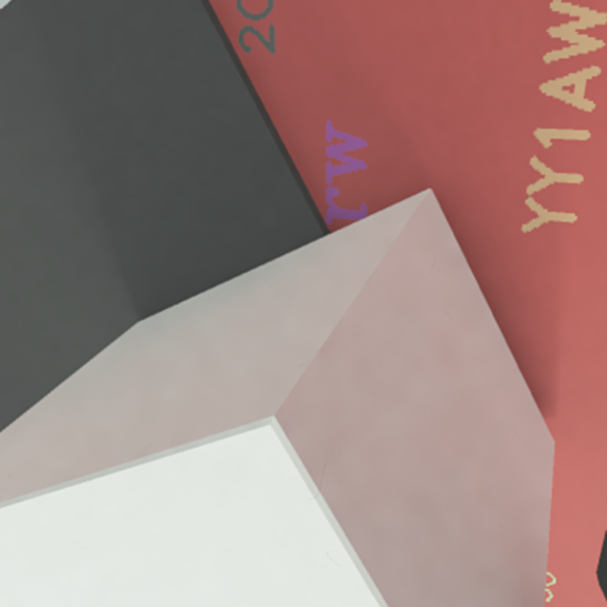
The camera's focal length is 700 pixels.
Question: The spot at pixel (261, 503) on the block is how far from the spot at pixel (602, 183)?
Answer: The distance is about 8 centimetres.

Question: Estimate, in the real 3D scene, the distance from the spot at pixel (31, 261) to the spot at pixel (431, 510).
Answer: Roughly 11.4 centimetres in a straight line.

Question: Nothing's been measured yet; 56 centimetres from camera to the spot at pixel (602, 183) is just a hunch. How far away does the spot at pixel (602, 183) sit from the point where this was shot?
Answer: Maybe 11.2 centimetres.

